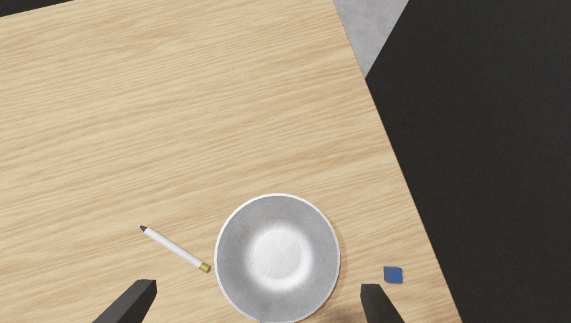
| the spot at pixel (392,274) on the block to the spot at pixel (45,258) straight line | 18.2 in. |
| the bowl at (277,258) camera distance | 15.7 in. |
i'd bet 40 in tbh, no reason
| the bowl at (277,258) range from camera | 15.7 in. |
